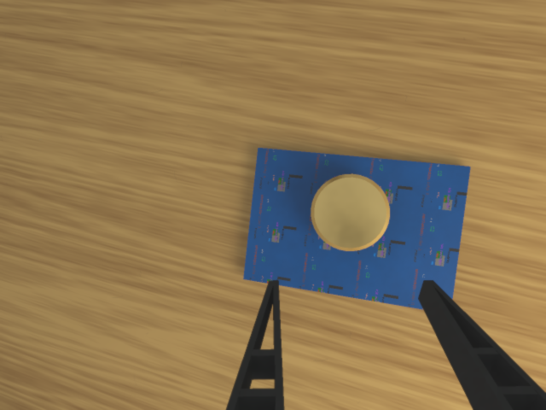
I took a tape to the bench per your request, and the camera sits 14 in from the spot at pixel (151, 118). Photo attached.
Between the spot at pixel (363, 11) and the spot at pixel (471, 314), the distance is 11.6 in.
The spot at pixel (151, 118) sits 14 in from the camera.
